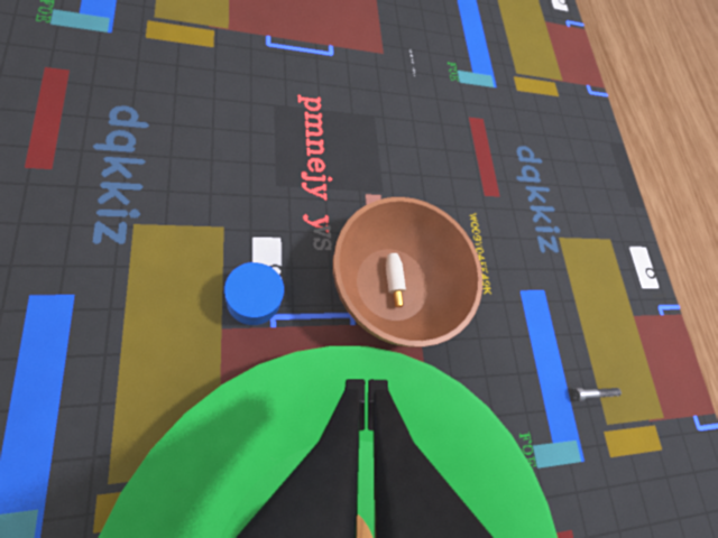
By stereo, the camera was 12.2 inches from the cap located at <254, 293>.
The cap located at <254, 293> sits 12.2 inches from the camera.
